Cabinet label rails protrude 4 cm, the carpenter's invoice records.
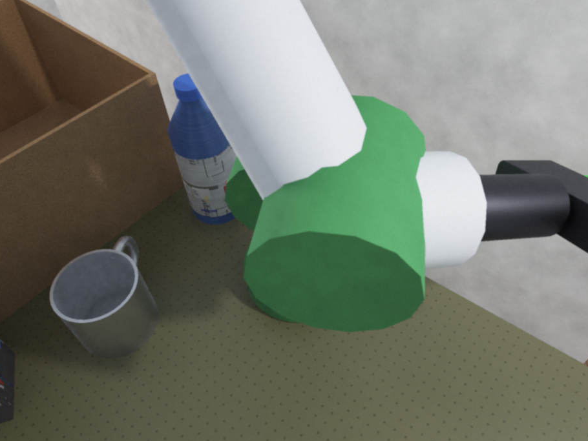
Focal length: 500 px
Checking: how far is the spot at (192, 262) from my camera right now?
around 58.9 cm
